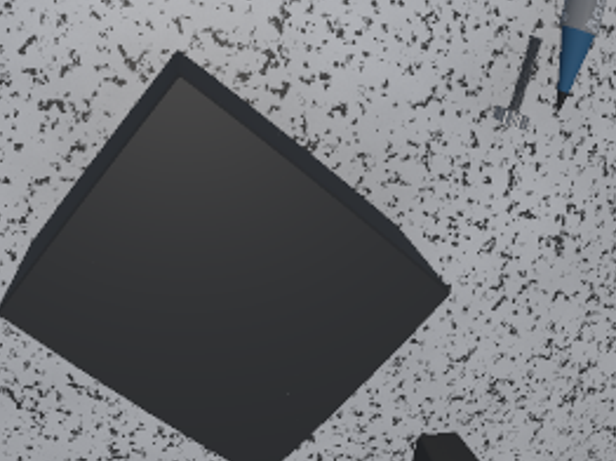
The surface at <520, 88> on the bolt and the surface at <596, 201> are 6 cm apart.
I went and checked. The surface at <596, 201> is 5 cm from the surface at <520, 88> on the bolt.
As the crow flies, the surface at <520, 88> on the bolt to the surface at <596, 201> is 5 cm.
